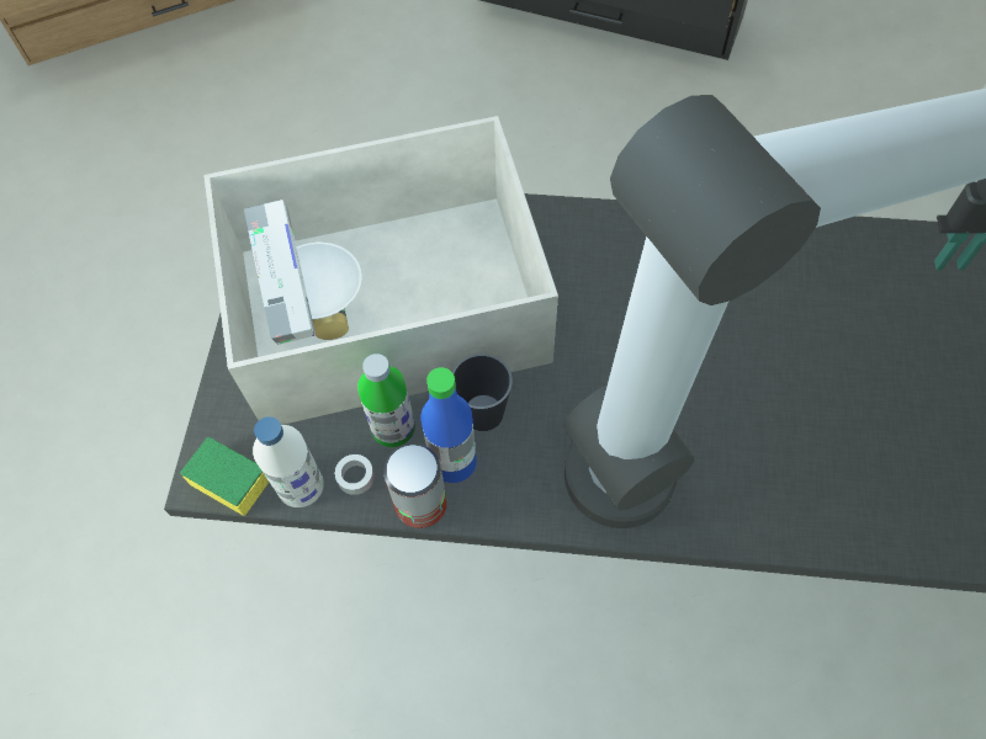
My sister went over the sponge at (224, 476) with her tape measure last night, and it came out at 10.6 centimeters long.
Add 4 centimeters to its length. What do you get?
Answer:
14.6 centimeters
